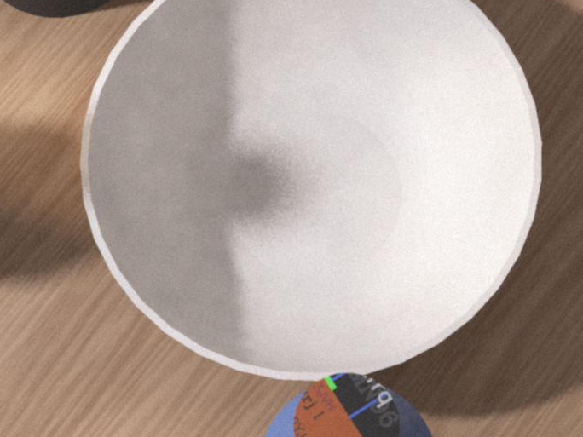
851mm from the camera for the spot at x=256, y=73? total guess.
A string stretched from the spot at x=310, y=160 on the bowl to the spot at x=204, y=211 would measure 50mm.
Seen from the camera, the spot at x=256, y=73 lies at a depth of 761mm.
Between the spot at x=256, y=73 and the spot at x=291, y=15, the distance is 30mm.
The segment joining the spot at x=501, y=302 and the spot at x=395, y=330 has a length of 56mm.
